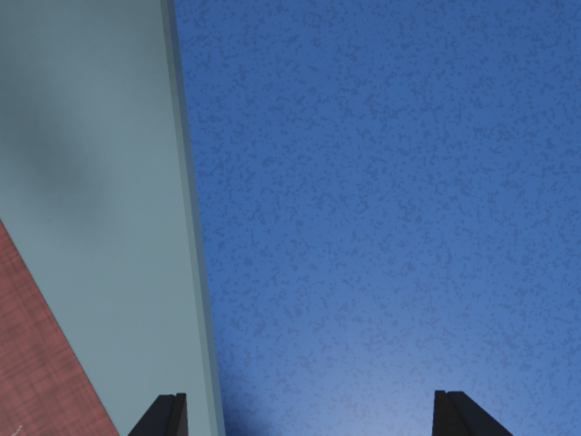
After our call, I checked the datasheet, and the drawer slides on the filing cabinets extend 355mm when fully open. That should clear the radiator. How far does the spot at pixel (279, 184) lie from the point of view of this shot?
about 924mm
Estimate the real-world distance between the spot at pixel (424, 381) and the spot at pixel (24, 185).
about 837mm
